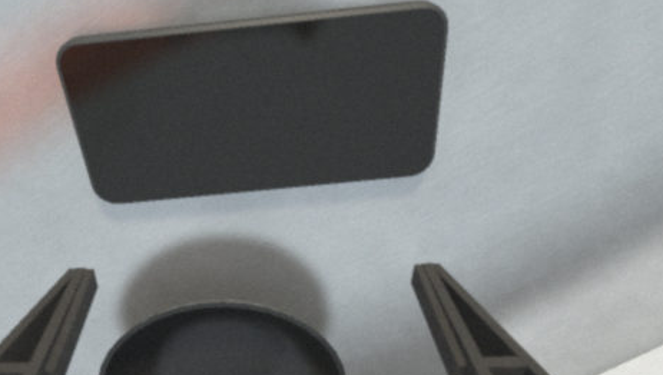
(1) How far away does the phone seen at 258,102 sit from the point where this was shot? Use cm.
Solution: 21
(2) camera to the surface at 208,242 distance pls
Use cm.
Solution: 24.9
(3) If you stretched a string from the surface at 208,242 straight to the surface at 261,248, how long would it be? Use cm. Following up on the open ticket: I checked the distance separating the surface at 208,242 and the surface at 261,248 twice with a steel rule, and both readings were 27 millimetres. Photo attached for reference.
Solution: 2.7
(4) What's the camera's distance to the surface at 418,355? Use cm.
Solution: 31
